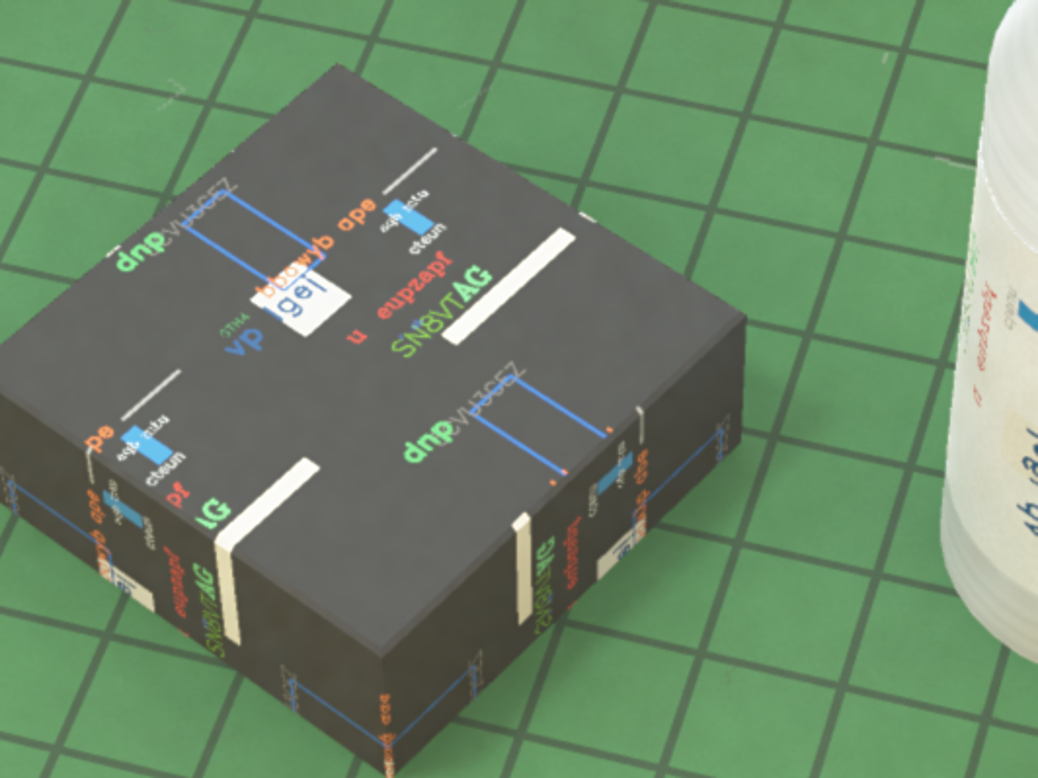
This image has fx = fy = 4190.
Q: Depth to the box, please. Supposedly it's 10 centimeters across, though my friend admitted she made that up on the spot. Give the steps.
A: True size: about 8.2 cm
Edge pixels: (130, 236), (604, 573)
Apparent size = sqrt((604 - 130)^2 + (573 - 236)^2) = 582 px
Depth = focal length * true size / apparent size = 4190 * 8.2 / 582 = 59.0 cm
